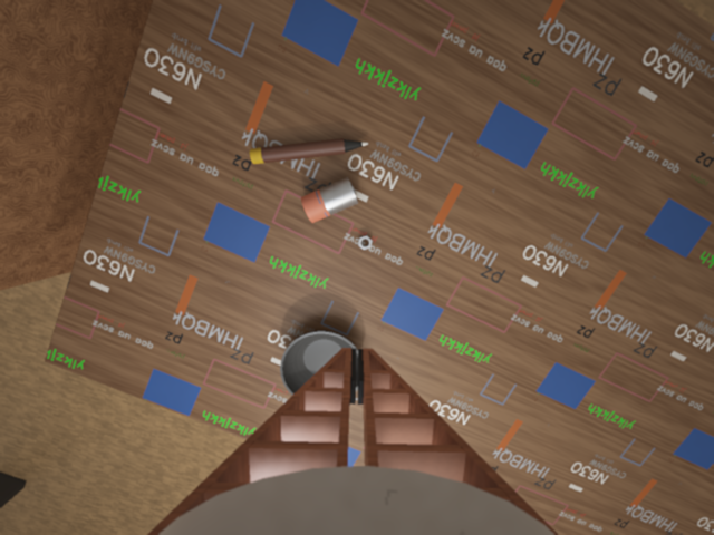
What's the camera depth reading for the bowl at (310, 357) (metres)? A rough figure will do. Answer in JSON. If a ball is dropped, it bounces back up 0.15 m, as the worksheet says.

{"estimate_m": 0.43}

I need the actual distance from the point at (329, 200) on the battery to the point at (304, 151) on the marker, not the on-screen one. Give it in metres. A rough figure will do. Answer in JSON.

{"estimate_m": 0.06}

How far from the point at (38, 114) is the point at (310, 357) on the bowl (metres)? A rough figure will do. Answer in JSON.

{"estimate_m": 0.54}

